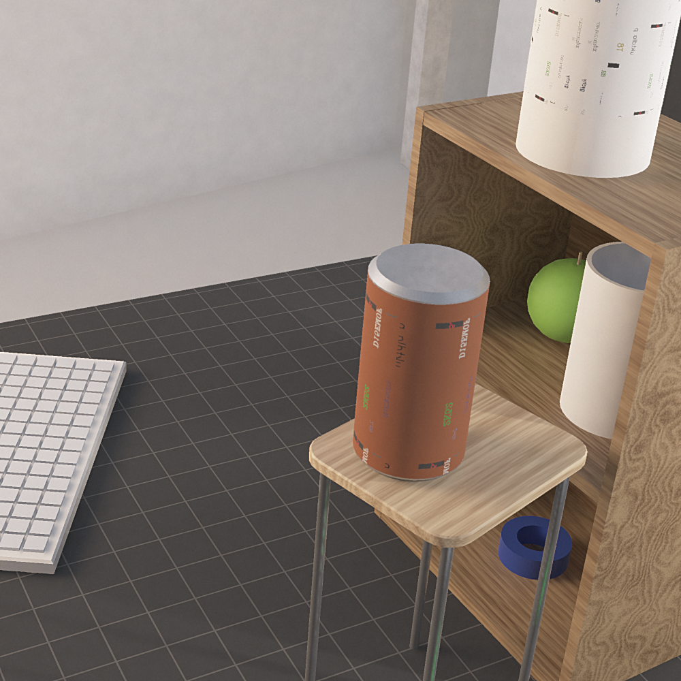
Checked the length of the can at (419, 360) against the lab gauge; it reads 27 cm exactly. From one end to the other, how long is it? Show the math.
Real span ≈ 27.0 cm (your figure)
So the length is 27.0 cm.
